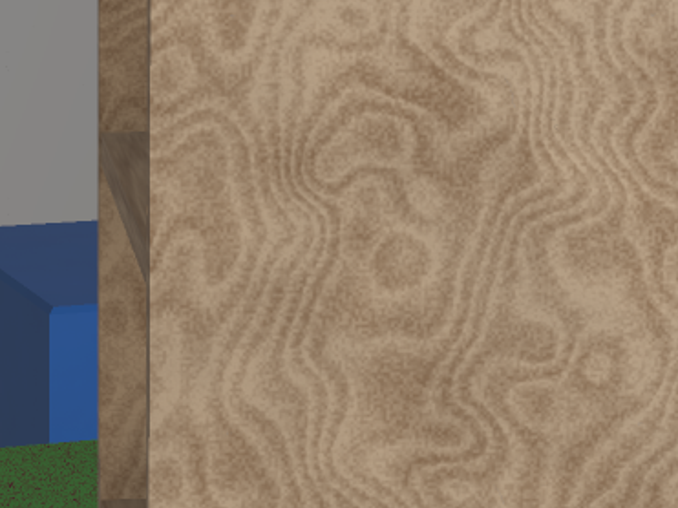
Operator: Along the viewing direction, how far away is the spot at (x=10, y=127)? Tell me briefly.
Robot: The spot at (x=10, y=127) is at a depth of 472.5 cm.
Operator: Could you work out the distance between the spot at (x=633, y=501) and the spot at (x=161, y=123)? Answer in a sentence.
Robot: The 3D distance between the spot at (x=633, y=501) and the spot at (x=161, y=123) comes to 19.4 cm.
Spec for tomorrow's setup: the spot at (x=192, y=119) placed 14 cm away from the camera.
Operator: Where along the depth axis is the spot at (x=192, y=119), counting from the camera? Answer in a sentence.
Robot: The camera is separated from the spot at (x=192, y=119) by 107.4 cm.
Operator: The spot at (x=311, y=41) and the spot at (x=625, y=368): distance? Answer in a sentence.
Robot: The vector from the spot at (x=311, y=41) to the spot at (x=625, y=368) has a length of 14.5 cm.
